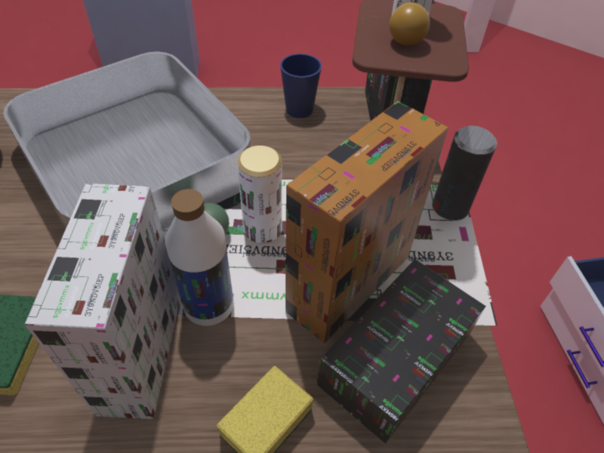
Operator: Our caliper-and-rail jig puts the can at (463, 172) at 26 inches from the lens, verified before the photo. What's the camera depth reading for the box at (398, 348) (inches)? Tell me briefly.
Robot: Seen from the camera, the box at (398, 348) lies at a depth of 21.1 inches.
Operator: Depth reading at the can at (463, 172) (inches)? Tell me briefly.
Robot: The can at (463, 172) has a depth from the camera of 26 inches.
